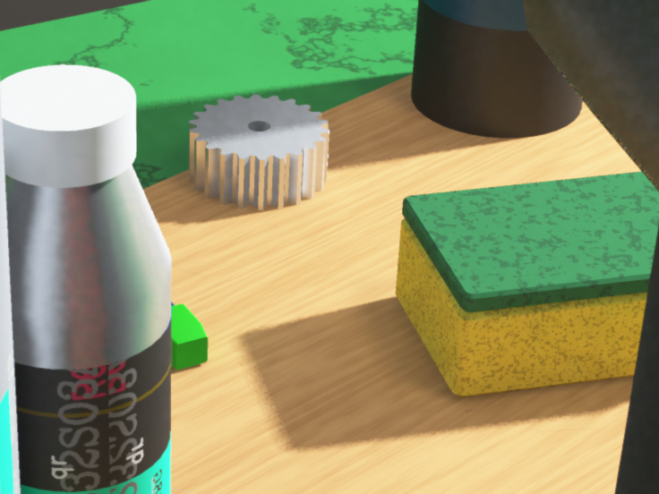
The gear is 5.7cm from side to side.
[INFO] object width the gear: 5.7cm
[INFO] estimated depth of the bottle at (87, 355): 52.4cm
